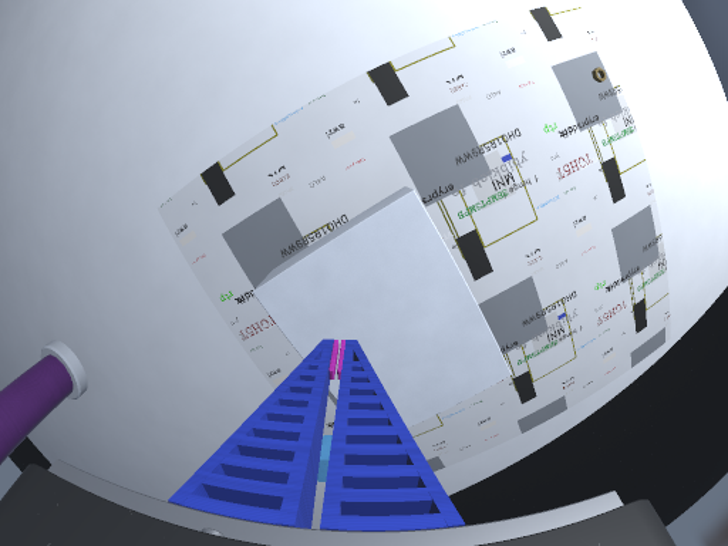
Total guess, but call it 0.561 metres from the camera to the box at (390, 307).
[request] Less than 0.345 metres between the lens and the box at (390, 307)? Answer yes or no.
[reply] Yes
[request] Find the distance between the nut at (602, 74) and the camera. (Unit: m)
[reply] The camera sees the nut at (602, 74) at a depth of 0.222 metres.
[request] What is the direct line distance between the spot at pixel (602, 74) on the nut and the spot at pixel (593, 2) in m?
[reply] Going straight from the spot at pixel (602, 74) on the nut to the spot at pixel (593, 2) covers 0.086 metres.
